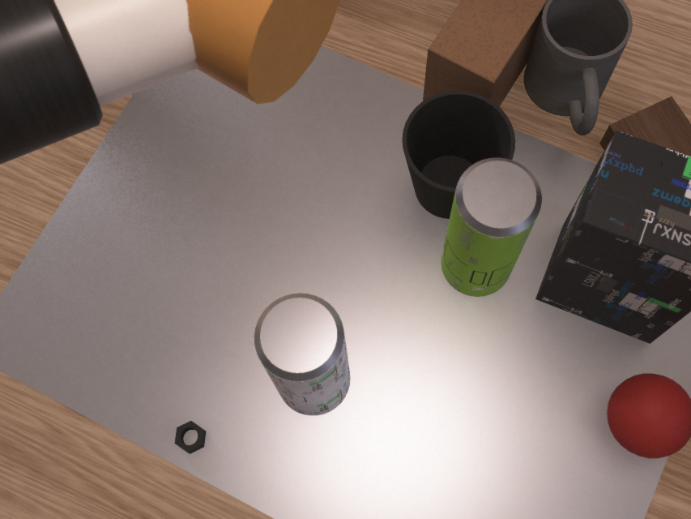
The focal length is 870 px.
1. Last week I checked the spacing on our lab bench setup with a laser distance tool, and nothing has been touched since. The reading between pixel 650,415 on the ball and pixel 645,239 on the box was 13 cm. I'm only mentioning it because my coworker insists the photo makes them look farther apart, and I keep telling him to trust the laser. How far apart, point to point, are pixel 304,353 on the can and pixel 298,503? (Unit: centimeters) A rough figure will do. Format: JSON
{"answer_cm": 15}
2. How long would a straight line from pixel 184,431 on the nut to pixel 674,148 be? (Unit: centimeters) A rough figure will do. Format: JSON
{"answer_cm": 41}
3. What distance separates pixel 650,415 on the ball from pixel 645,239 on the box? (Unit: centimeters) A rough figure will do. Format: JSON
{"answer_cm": 13}
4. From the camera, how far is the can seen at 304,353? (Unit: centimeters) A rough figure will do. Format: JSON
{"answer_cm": 49}
